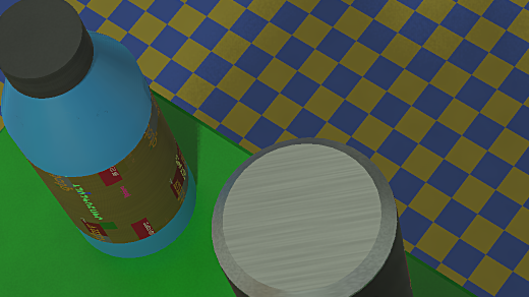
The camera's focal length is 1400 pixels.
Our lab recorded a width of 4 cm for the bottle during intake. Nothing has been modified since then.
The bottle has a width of 4 cm.
